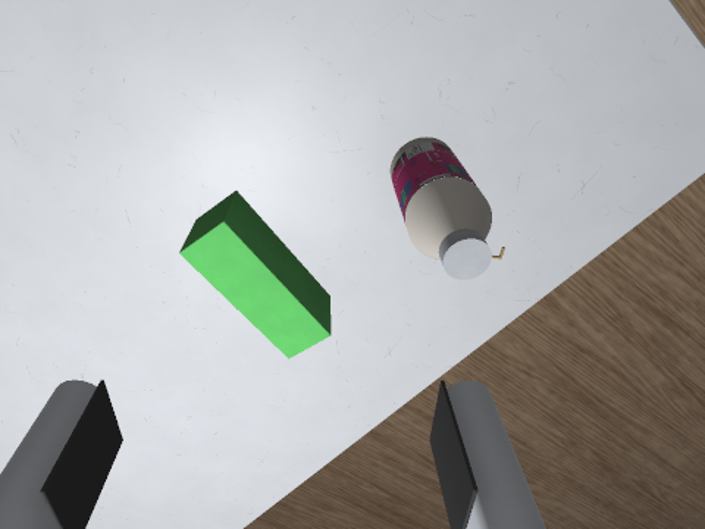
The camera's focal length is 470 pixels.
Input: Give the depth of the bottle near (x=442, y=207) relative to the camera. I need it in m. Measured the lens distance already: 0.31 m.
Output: 0.31 m
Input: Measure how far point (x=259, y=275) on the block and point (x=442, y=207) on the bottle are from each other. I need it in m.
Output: 0.172 m
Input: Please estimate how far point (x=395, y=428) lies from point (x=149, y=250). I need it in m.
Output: 1.699 m
